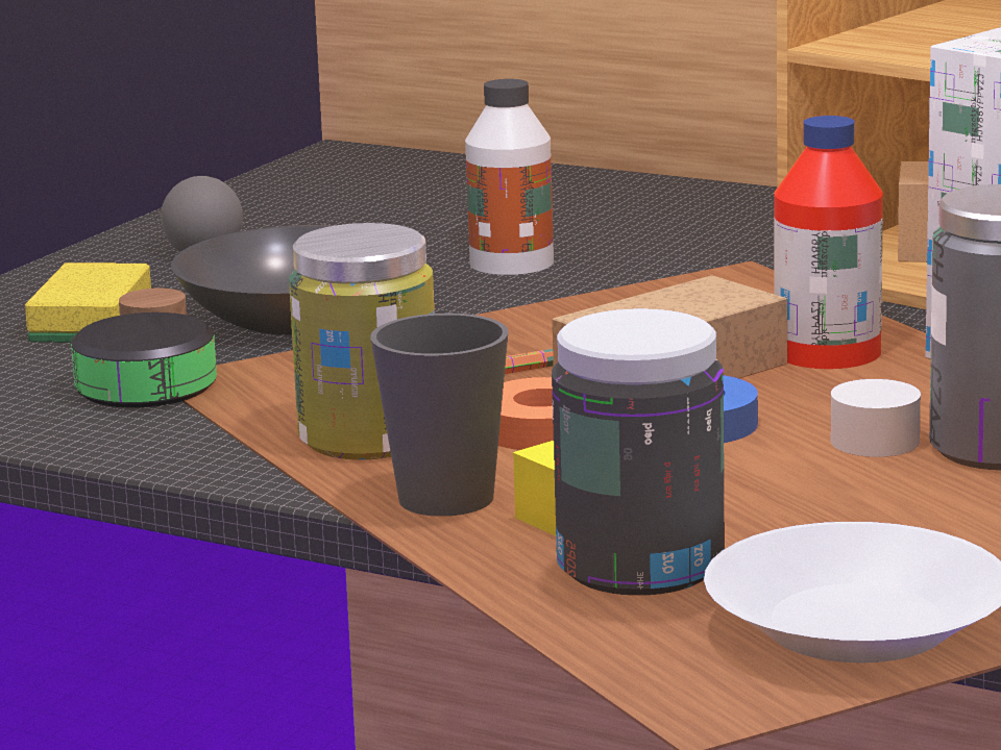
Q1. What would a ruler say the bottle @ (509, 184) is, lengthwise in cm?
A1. 13 cm

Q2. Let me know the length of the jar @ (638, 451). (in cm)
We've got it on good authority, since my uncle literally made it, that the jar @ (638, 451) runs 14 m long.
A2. I think there's been a mix-up: it looks like 14 cm, not 14 m.

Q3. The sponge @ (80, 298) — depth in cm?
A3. 178 cm

